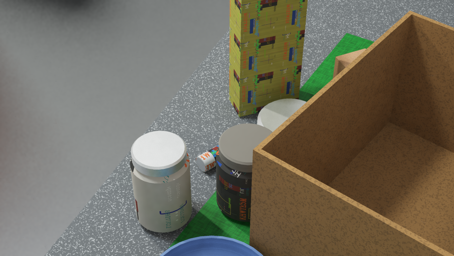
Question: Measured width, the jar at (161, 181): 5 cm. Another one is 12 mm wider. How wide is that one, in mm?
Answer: 62 mm.

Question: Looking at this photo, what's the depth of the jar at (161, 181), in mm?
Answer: Around 597 mm.

